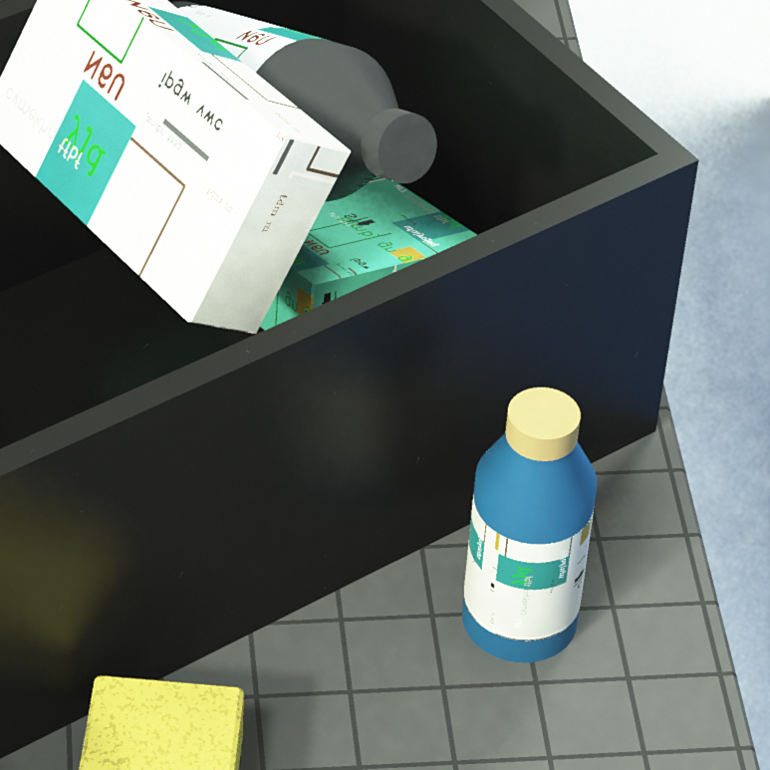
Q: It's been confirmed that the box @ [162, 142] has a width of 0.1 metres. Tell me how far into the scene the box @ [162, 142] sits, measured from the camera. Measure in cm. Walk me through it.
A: Real size = 10.0 cm (from the question)
Endpoints: (88, 226), (231, 53)
Size in the image = √((231 − 88)² + (226 − 53)²) = 224 px
Focal length ≈ 2890 px
Distance = focal length × real size ÷ size in the image = 2890 × 10.0 ÷ 224 = 129.0 cm
